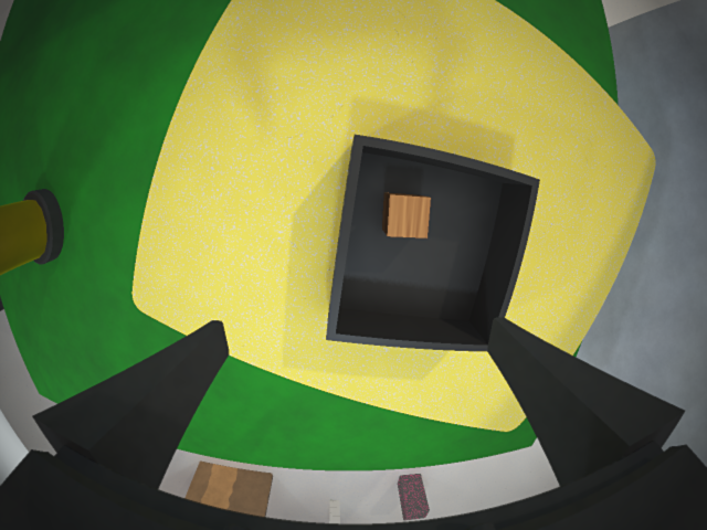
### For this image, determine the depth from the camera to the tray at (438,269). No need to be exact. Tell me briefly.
It's roughly 24 cm from the lens.

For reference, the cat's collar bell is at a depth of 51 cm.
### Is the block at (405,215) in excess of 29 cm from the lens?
No.

